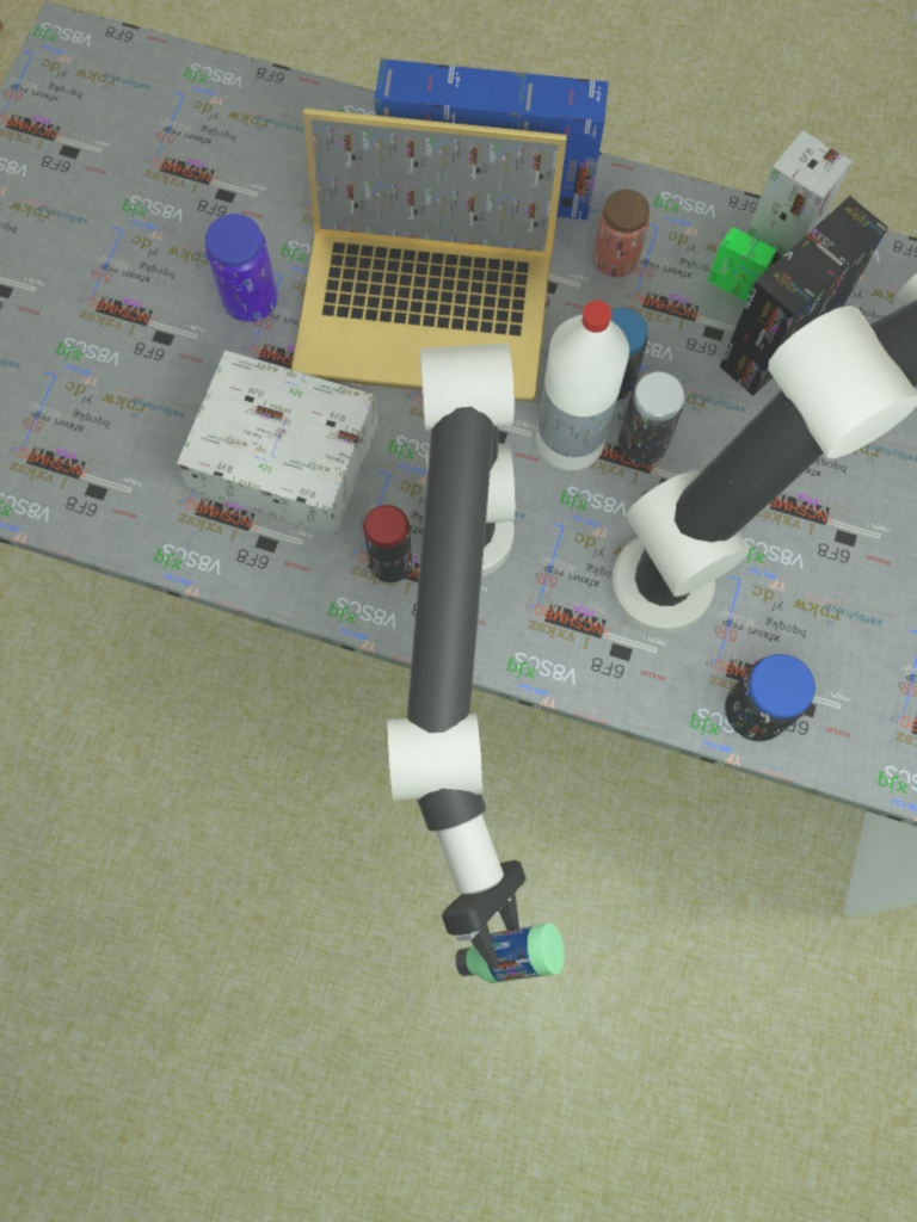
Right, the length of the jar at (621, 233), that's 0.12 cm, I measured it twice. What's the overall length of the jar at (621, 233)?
0.12 cm can't be right. It looks like about 0.12 m.
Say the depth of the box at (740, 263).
Around 1.63 m
